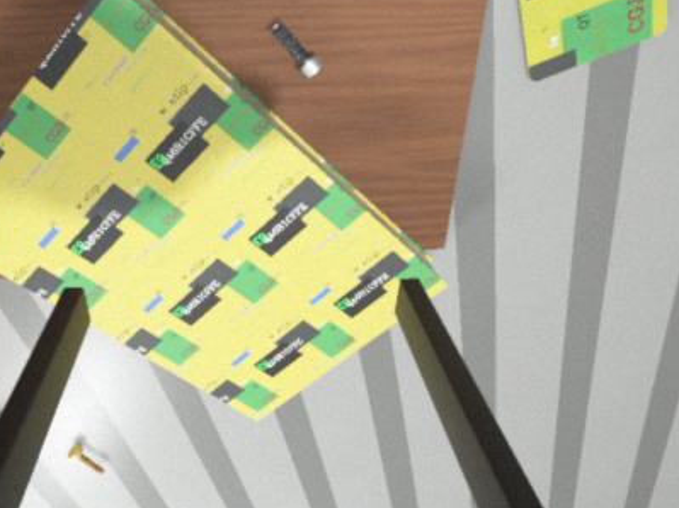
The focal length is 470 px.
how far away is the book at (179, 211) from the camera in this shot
Approximately 0.189 meters

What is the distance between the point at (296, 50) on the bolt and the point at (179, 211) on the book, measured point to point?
Approximately 0.08 meters

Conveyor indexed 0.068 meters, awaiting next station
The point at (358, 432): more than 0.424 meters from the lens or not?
No

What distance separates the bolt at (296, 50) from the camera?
Approximately 0.174 meters

